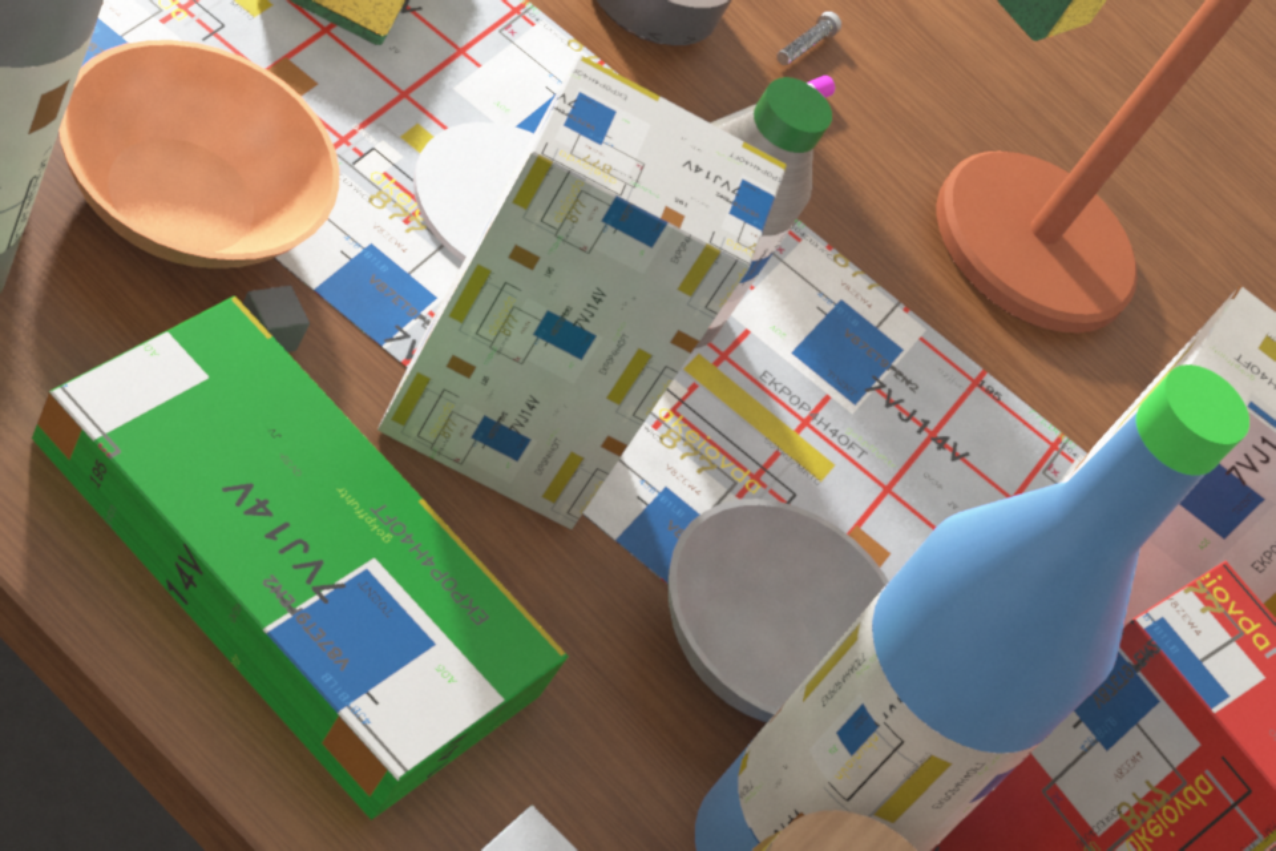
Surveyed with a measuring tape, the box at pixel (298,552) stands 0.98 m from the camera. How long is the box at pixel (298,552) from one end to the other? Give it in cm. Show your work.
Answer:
Depth = 98.0 cm (as stated)
Endpoints: (126, 353), (475, 744)
Apparent size = sqrt((475 - 126)^2 + (744 - 353)^2) = 524 px
Focal length: about 2600 px
Actual size = depth * apparent size / focal length = 98.0 * 524 / 2600 = 19.8 cm
